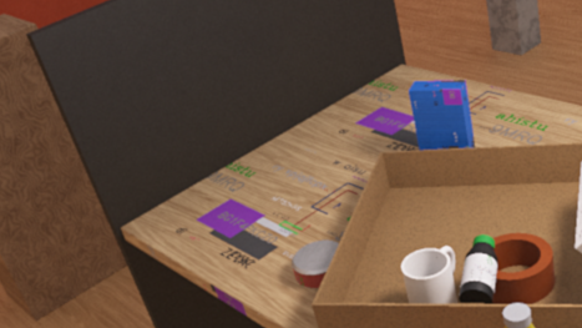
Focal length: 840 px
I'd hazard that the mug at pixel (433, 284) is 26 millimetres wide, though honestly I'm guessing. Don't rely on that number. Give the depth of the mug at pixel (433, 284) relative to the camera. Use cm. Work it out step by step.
Actual size ≈ 6.5 cm
Edges: (404, 278), (453, 275)
Size in pixels = √((453 - 404)² + (278 - 275)²) = 49 px
Distance = focal length · actual size / size in pixels = 840 · 6.5 / 49 = 111.4 cm
